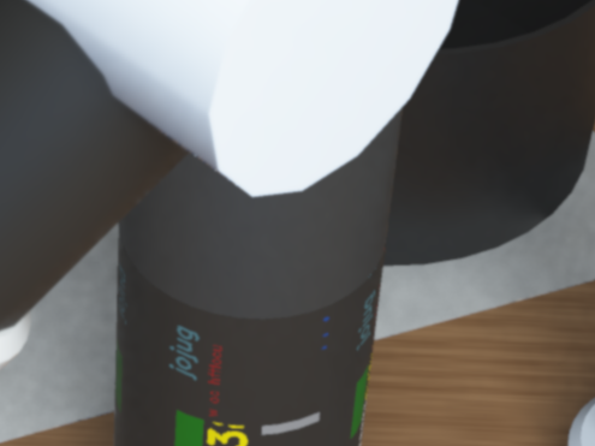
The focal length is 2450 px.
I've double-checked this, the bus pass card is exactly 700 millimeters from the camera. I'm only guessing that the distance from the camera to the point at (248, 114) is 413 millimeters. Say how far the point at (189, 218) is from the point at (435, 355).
They're about 255 millimeters apart.

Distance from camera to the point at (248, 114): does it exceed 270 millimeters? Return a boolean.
True

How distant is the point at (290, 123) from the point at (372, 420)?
Straight line: 606 millimeters.

